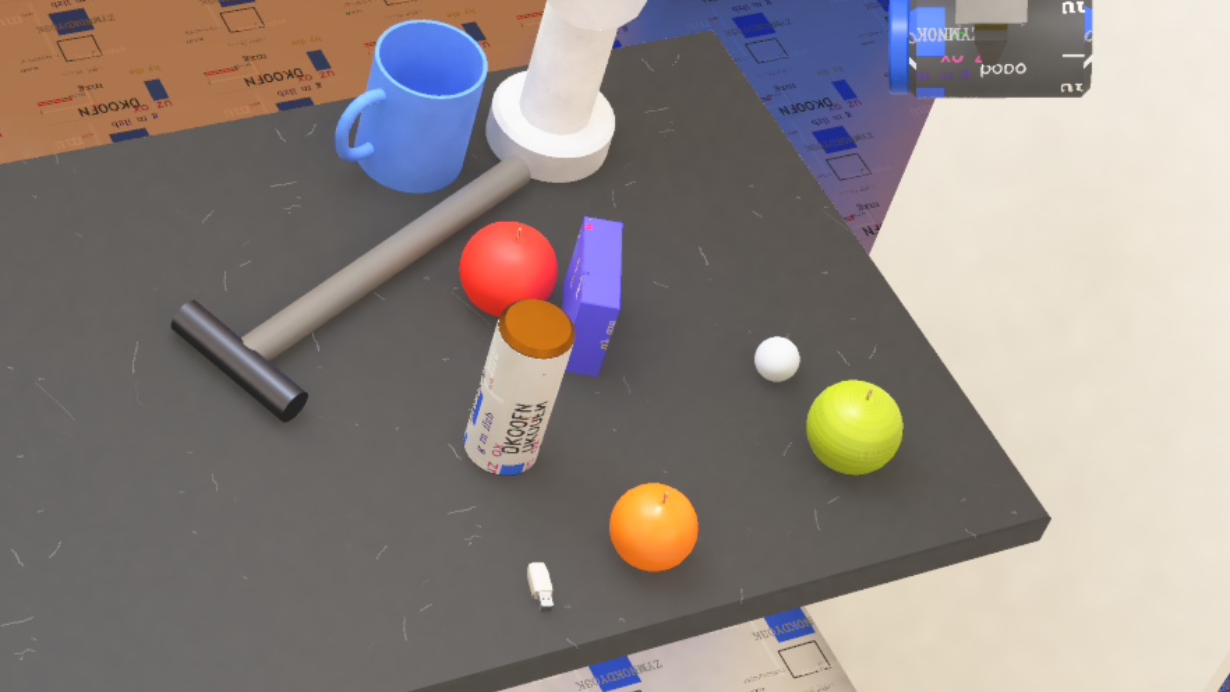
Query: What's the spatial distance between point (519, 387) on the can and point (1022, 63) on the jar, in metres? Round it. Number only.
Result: 0.5
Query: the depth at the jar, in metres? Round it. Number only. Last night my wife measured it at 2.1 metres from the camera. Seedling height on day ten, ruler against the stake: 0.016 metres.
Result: 2.1
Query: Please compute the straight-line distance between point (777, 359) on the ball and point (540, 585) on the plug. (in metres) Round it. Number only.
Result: 0.3
